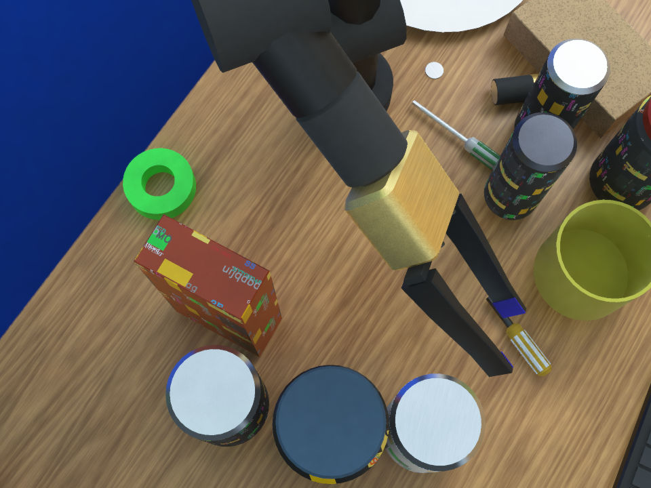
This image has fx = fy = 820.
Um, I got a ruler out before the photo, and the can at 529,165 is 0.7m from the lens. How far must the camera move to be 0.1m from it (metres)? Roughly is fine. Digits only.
0.6

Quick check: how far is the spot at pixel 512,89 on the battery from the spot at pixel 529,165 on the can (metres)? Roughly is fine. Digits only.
0.17

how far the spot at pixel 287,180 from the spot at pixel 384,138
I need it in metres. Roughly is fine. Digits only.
0.31

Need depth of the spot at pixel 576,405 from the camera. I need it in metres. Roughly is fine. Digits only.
0.78

